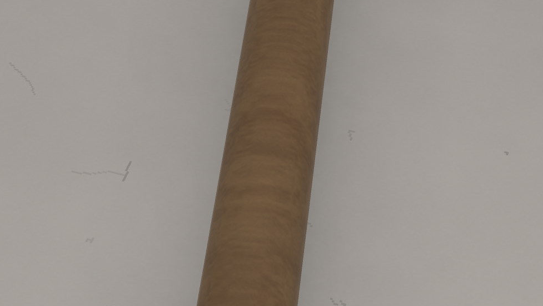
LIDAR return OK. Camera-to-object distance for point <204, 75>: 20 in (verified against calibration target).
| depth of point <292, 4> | 19.3 in |
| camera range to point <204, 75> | 20 in |
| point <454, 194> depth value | 18.6 in |
